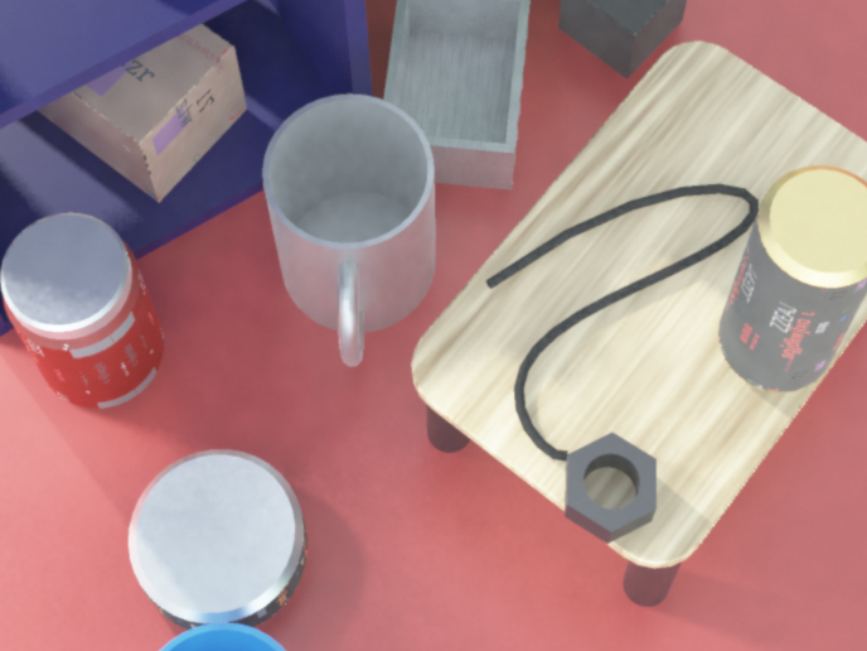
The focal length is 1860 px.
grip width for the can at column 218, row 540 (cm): 9
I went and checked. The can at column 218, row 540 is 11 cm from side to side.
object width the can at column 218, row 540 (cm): 11
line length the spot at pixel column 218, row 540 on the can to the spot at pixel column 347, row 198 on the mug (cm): 26
